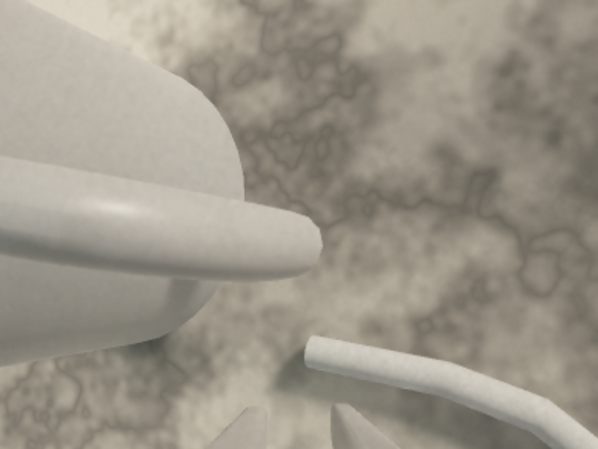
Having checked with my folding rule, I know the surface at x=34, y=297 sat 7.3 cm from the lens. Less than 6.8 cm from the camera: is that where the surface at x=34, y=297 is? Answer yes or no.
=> No.
